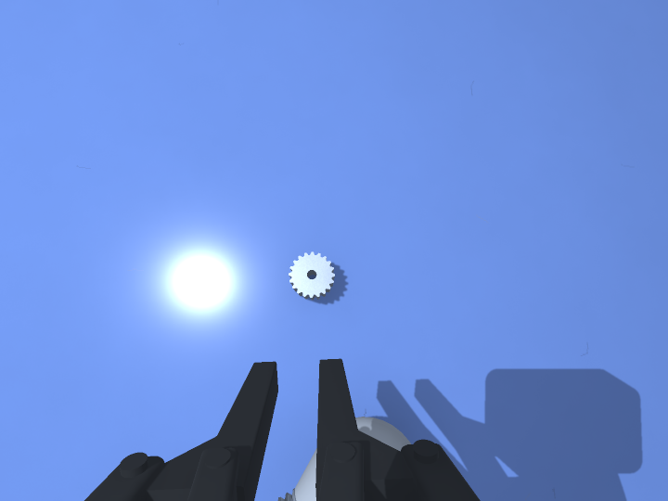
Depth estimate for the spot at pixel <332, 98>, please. 26.5cm
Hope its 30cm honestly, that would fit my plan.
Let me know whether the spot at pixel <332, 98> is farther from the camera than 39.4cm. Nope
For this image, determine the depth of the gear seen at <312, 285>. 21.9cm
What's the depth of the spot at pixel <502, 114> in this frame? 26.6cm
